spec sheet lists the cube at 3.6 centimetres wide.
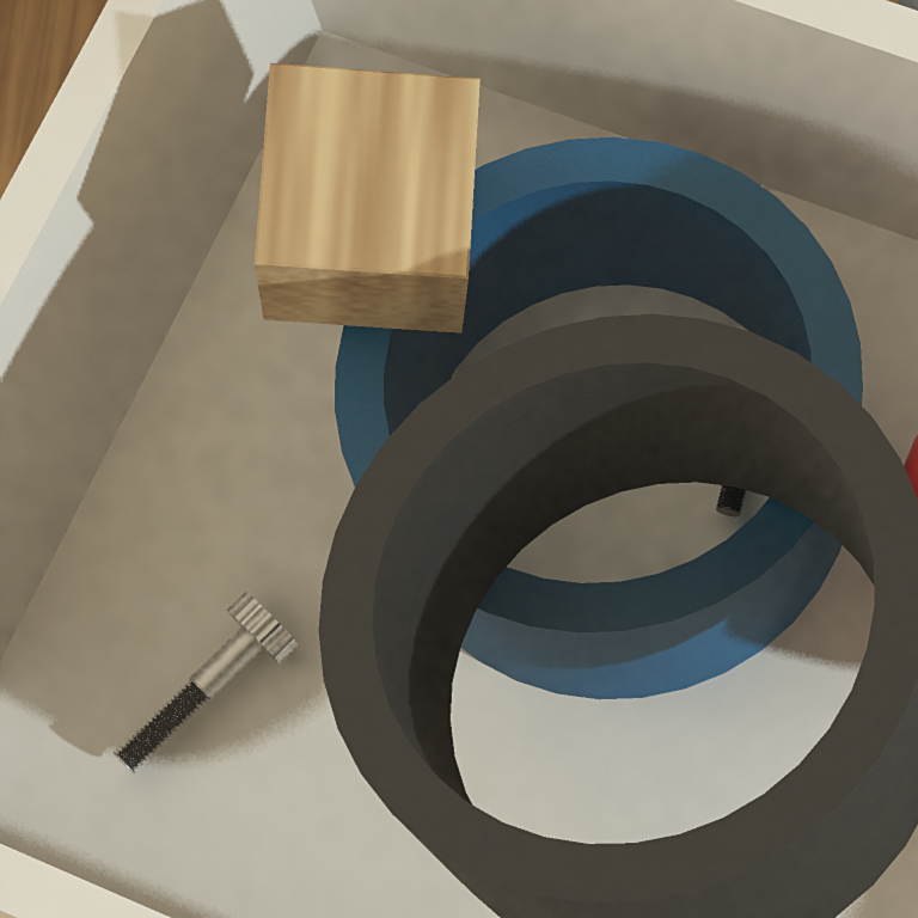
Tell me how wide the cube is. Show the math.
Physical size = 3.6 cm (your figure)
No estimate is needed, so the answer is 3.6 cm.
